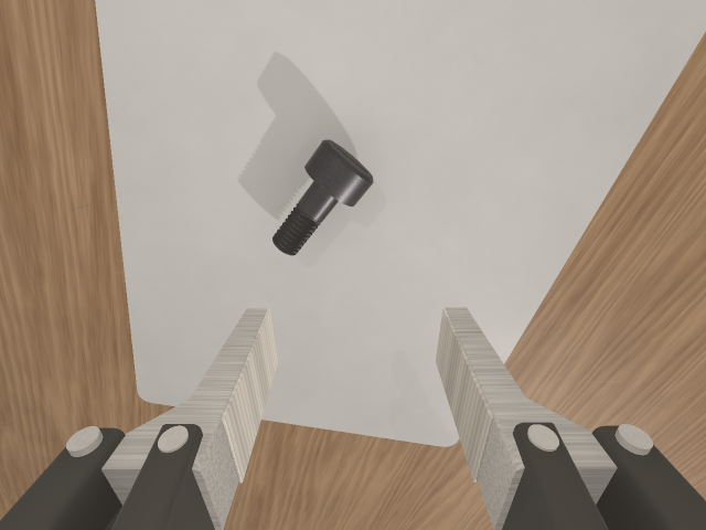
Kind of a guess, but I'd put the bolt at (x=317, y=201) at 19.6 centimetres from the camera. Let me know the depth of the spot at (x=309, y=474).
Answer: It's roughly 36.8 centimetres from the lens.
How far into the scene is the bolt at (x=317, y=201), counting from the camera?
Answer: 19.1 centimetres from the camera.
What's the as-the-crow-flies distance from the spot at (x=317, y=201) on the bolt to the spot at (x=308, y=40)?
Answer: 8.8 centimetres
